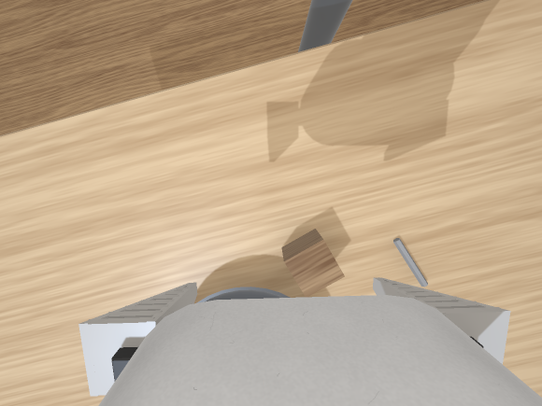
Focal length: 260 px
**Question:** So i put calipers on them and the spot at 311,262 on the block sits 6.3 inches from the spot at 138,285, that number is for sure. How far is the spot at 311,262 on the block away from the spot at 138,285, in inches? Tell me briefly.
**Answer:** According to the information above, 6.3 inches.

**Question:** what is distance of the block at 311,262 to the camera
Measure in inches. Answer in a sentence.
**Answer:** It's 7.8 inches away.

